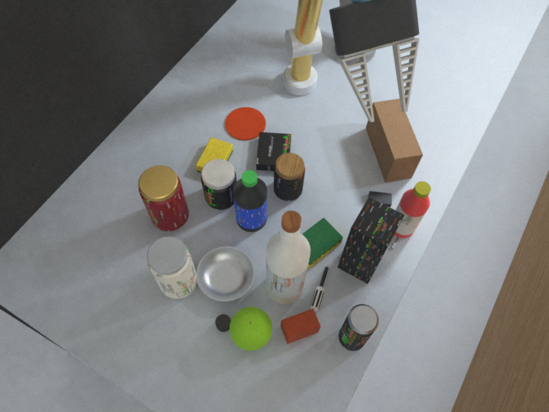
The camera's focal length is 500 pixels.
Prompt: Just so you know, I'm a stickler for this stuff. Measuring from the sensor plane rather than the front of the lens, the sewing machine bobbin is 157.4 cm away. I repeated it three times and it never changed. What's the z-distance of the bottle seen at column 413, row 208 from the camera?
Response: 97.1 cm

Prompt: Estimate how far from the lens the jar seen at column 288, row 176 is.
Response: 102.5 cm

